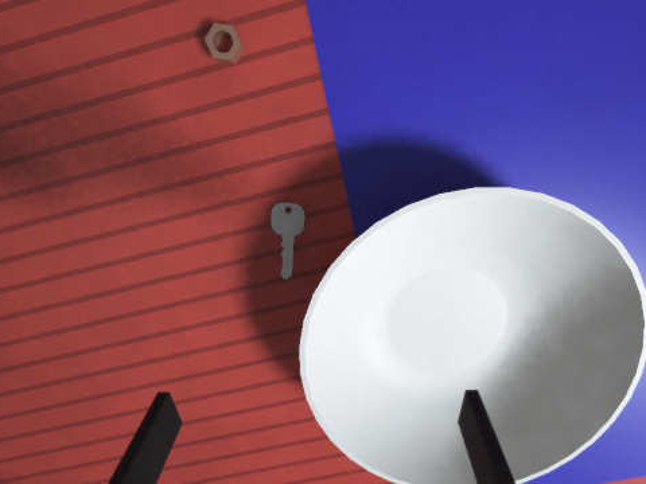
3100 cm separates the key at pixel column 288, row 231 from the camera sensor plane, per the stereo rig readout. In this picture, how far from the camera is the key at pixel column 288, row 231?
I think there's been a mix-up: it looks like 20.2 cm, not 3100 cm.

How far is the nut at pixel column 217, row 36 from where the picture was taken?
~17.6 cm

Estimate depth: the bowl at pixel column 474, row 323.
~21.1 cm

